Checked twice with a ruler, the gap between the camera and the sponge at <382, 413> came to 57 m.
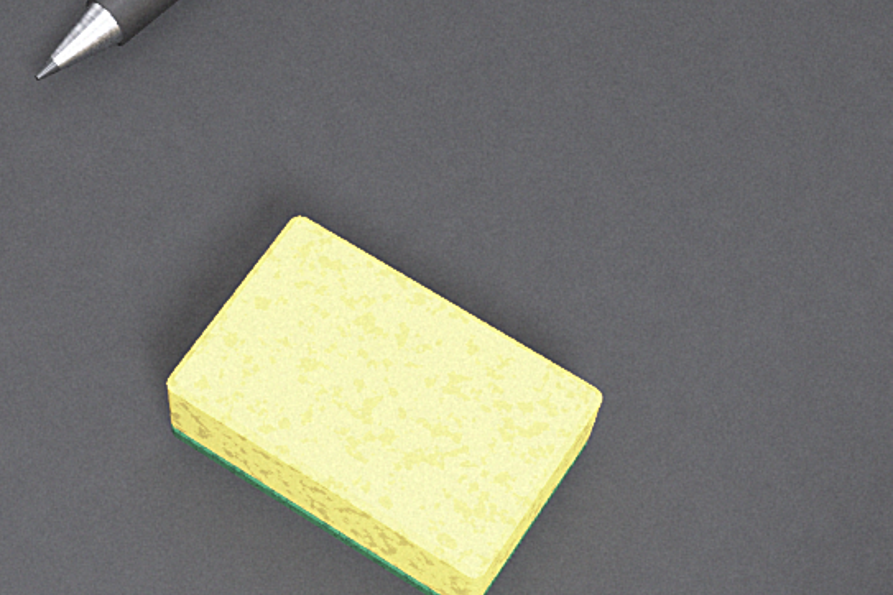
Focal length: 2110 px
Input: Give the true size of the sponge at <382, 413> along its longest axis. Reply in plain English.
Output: It comes to about 10.3 centimeters.
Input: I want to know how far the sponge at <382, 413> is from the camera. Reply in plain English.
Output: Roughly 57.1 centimeters. The 57 m figure must have the wrong number or unit.
